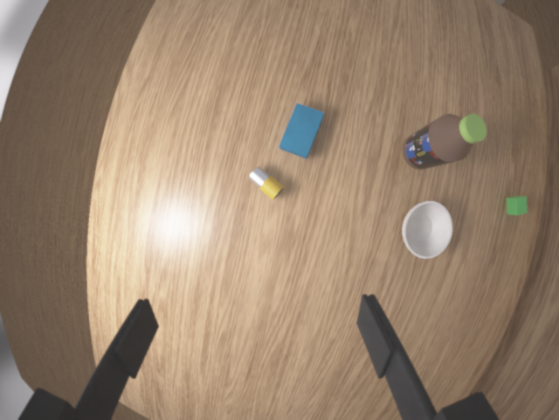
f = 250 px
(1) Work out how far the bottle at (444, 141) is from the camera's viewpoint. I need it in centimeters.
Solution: Its depth is about 23.7 cm.
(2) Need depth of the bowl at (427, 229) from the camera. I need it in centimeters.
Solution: That's 35.8 cm.
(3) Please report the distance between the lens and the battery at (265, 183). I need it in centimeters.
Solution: Depth: 36.6 cm.
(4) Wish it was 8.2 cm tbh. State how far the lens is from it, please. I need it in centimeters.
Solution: Around 36.6 cm.
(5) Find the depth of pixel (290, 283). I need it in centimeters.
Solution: Roughly 39.6 cm.
